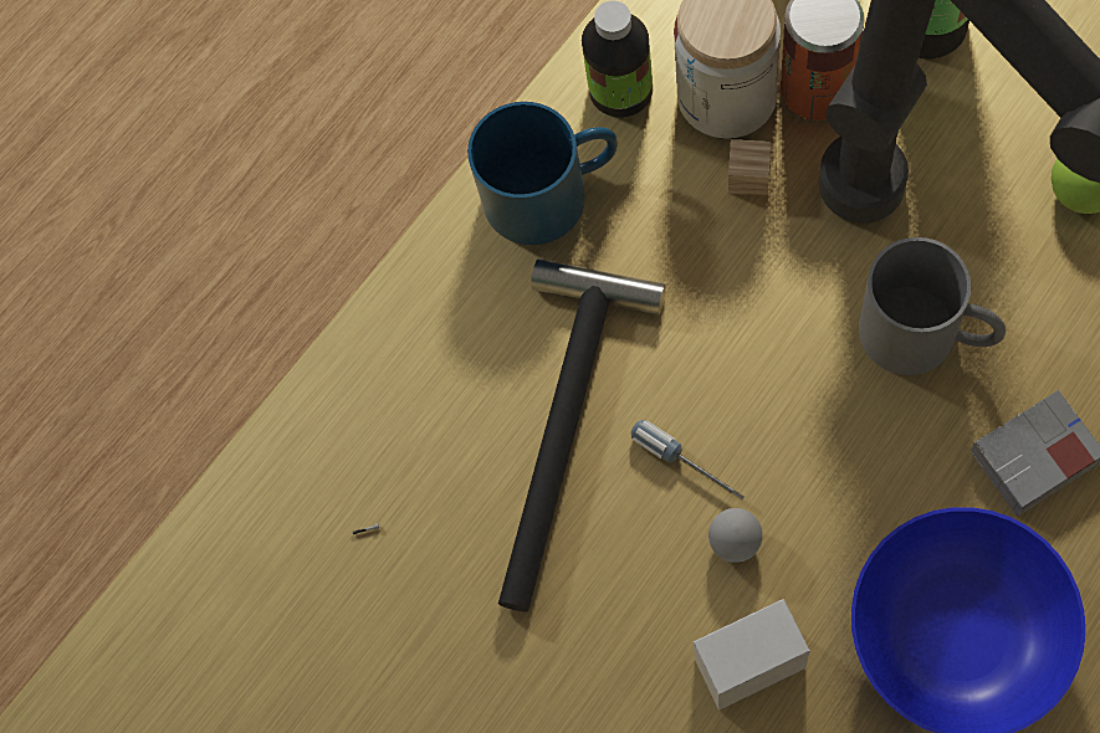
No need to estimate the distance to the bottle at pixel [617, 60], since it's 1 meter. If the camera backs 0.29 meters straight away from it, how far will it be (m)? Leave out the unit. 1.29
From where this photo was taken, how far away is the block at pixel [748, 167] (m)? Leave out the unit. 1.02
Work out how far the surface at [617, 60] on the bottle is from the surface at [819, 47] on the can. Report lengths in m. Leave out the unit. 0.12
